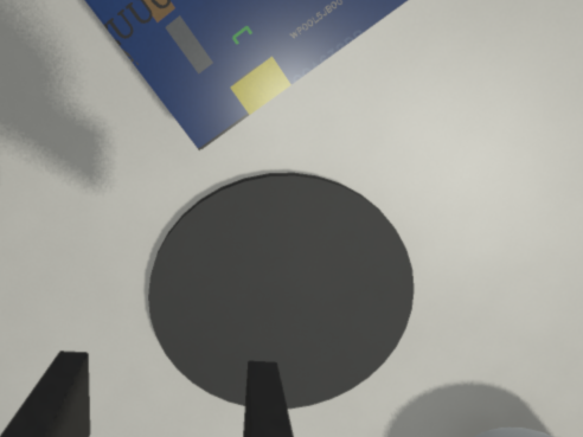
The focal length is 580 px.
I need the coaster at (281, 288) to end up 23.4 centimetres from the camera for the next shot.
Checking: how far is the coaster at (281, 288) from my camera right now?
~20.1 centimetres

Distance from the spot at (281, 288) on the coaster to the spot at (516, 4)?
~11.3 centimetres

